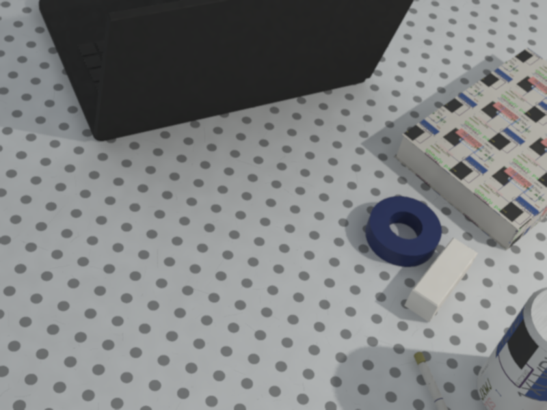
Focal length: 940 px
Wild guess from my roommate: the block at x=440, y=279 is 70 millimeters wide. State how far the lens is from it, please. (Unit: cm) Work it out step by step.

True span ~ 2.8 cm
Edges: (428, 269), (453, 288)
Apparent span = sqrt((453 - 428)**2 + (288 - 269)**2) = 31 px
Distance = focal length * true span / apparent span = 940 * 2.8 / 31 = 84.9 cm
